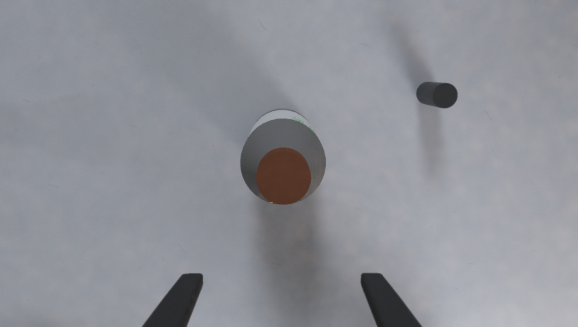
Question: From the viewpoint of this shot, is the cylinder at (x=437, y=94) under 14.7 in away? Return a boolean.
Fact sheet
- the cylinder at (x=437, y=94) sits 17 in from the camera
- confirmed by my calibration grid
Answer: false

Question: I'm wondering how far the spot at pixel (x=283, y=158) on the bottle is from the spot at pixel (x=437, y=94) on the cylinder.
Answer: 7.5 in

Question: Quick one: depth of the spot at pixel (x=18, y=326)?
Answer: 20.8 in

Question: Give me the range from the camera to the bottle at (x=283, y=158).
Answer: 12.6 in

